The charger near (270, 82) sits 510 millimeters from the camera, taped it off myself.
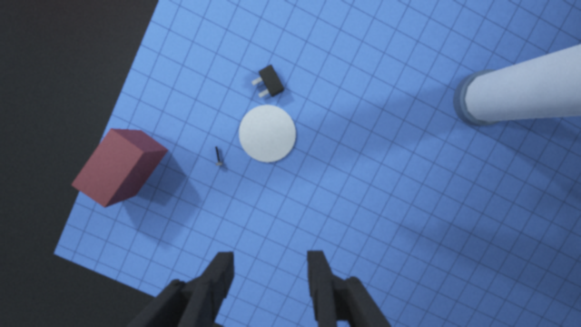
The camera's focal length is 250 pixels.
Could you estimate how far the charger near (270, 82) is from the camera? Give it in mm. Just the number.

510

